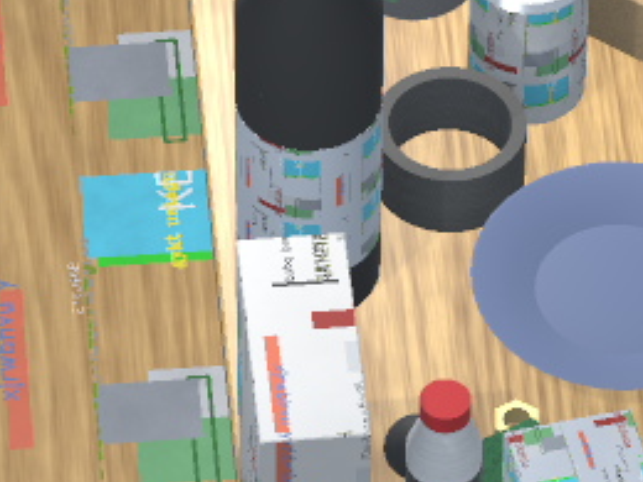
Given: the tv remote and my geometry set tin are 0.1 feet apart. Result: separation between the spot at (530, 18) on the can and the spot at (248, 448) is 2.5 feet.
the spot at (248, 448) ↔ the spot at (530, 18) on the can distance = 2.5 feet.
